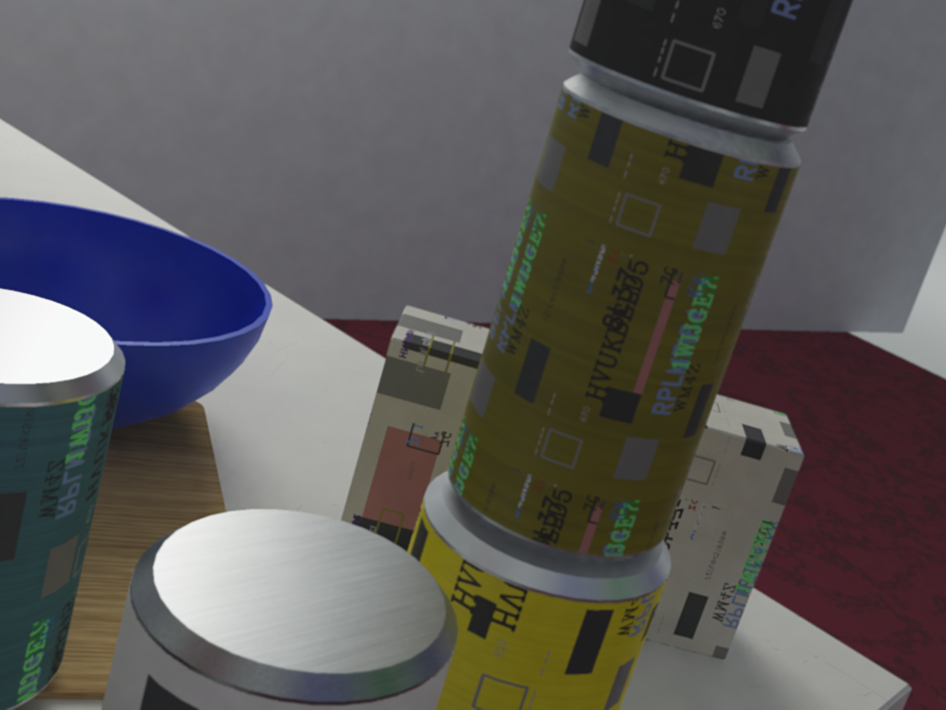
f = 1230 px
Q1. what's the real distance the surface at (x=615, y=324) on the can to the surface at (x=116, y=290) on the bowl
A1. I get 39.8 centimeters.

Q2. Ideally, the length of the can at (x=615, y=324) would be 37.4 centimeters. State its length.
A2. Roughly 12 centimeters at its longest.

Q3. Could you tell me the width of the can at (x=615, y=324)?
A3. It measures about 6.3 centimeters.

